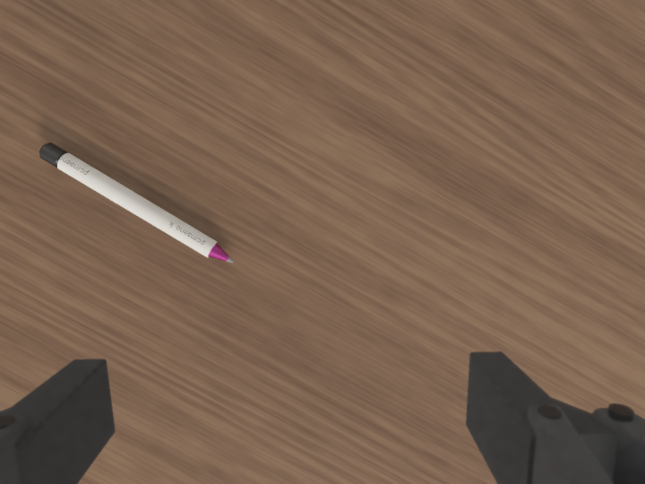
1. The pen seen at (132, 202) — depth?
0.208 m
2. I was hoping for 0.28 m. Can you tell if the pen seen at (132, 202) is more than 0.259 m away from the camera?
No
